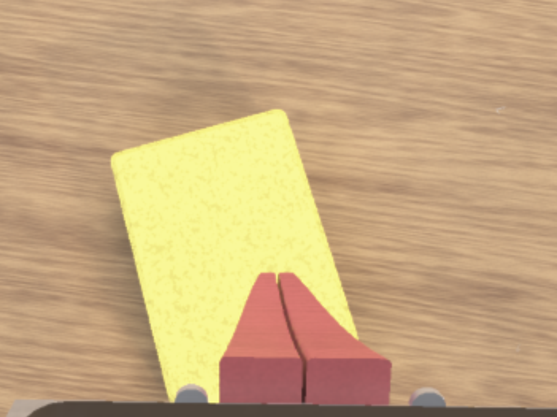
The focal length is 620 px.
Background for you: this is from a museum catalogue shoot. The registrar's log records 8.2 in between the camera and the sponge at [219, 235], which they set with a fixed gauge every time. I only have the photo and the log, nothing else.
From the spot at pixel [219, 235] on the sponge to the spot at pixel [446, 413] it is 5.1 in.
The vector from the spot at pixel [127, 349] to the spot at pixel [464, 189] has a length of 5.6 in.
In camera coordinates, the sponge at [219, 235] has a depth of 8.2 in.
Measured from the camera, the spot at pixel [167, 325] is 8 in away.
